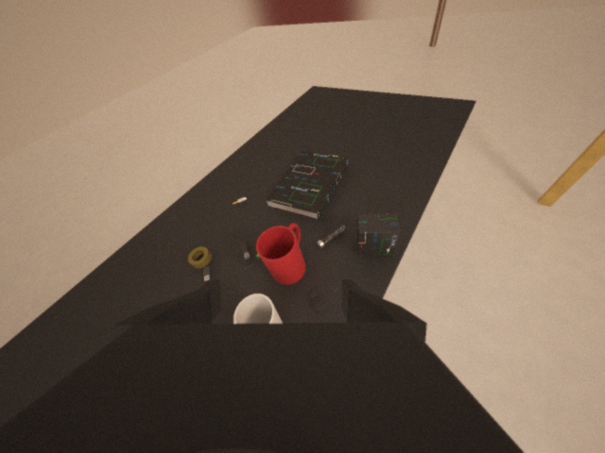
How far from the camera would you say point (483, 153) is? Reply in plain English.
In camera coordinates, point (483, 153) has a depth of 145.7 cm.
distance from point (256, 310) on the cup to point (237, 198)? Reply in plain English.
The Euclidean distance from point (256, 310) on the cup to point (237, 198) measures 38.8 cm.
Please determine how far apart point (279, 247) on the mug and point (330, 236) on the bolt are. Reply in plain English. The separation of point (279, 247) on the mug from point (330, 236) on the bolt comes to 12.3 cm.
The vector from point (279, 247) on the mug to point (330, 236) on the bolt has a length of 12.3 cm.
